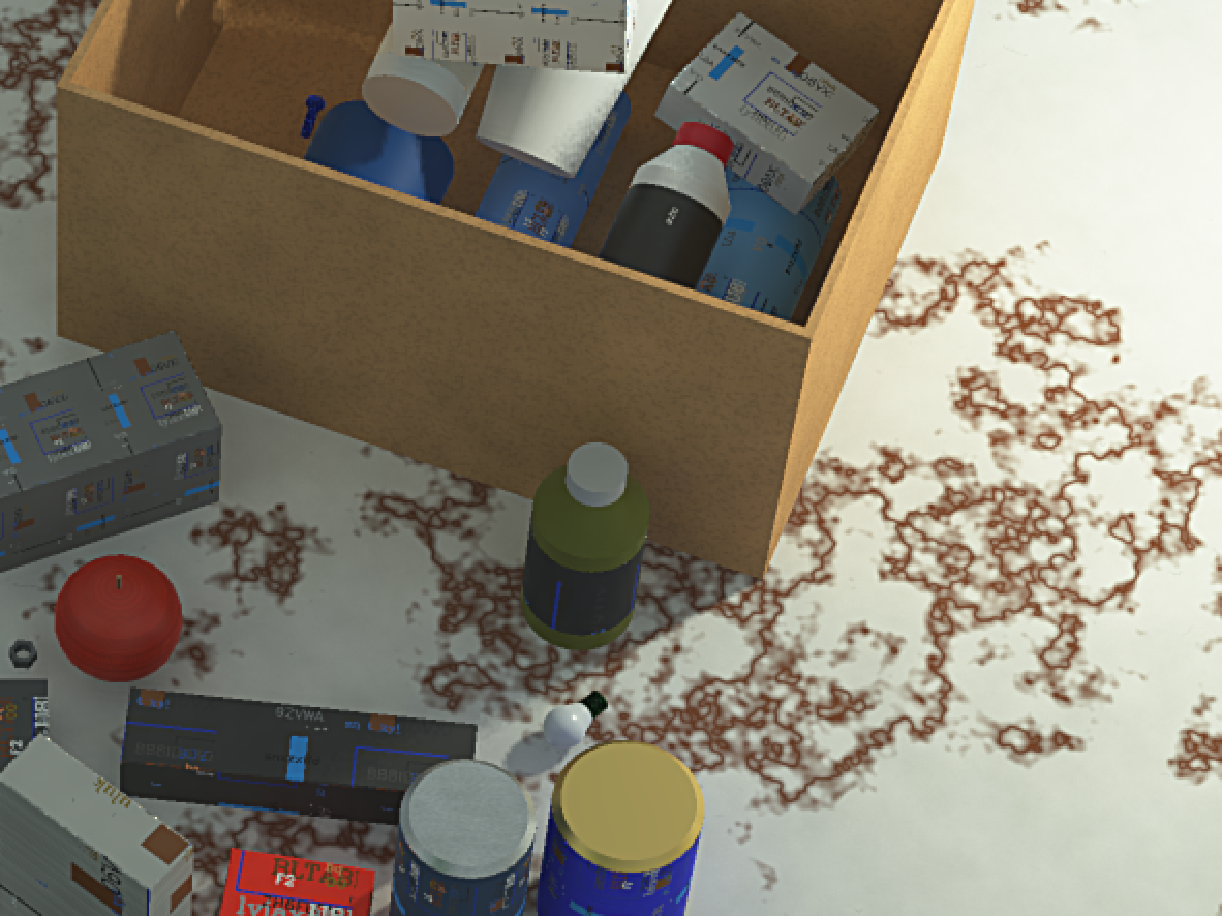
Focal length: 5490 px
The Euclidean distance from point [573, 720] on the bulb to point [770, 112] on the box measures 0.35 metres.
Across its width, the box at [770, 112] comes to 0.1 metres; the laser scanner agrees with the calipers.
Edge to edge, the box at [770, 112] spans 0.1 metres.
